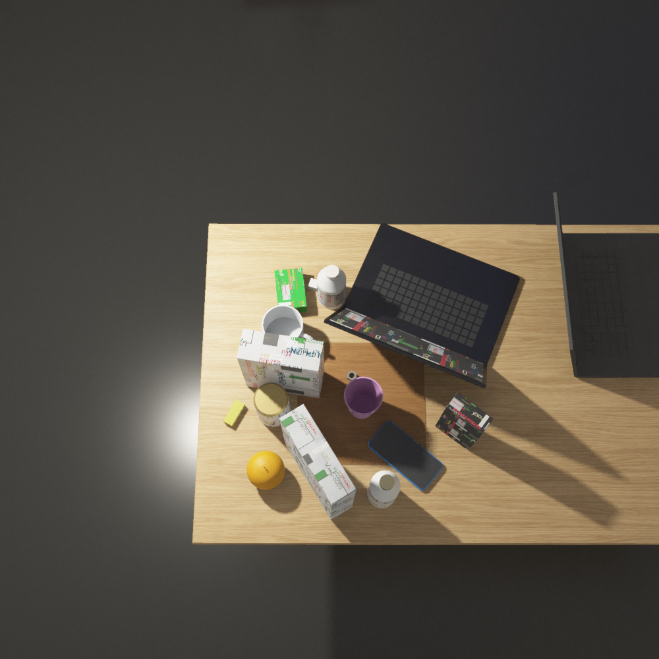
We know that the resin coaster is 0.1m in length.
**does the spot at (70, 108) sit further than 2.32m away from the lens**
Yes.

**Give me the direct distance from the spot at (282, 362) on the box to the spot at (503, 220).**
1.47m.

